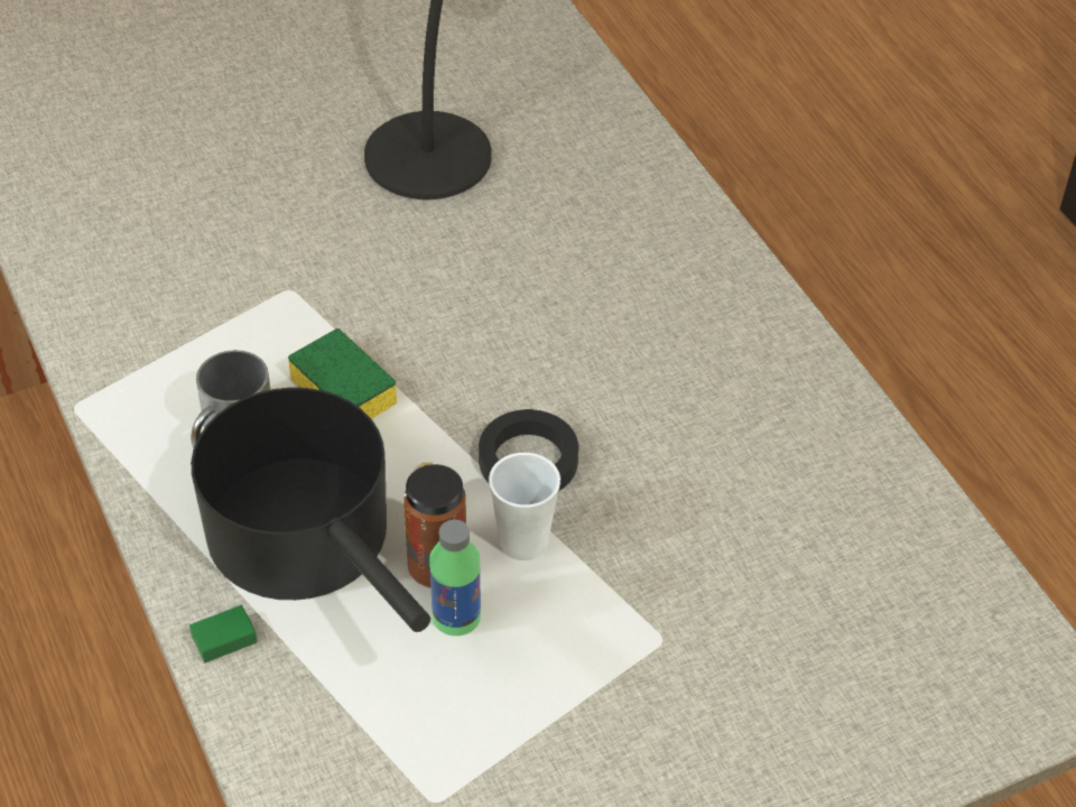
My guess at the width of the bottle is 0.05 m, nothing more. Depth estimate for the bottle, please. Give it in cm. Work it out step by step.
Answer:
Real size ≈ 4.9 cm
Edge pixels: (430, 579), (479, 577)
Apparent size = sqrt((479 - 430)^2 + (579 - 577)^2) = 49 px
Focal length ≈ 1950 px
Depth = focal length * real size / apparent size = 1950 * 4.9 / 49 = 195.0 cm
